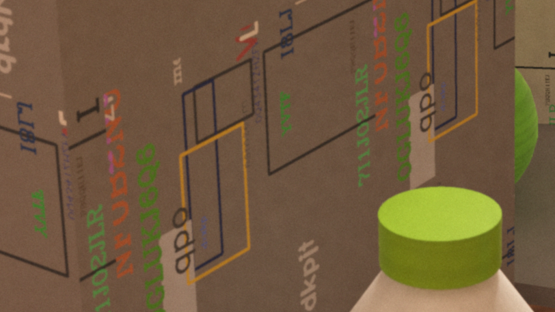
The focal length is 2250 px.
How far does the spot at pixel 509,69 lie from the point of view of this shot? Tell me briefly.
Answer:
Roughly 709 mm from the viewpoint.
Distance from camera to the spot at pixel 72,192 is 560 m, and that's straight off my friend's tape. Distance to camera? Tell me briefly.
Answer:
About 558 mm, going by the photo. Is 560 m a typo?
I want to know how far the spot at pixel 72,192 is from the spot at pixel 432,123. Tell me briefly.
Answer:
Approximately 159 mm.
